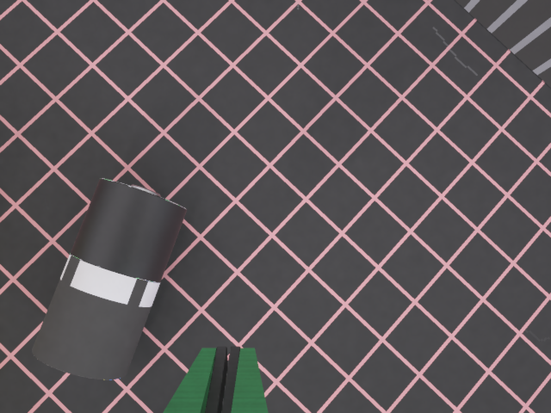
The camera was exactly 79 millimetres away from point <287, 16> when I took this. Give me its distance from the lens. 79 millimetres, going by the figure you gave.
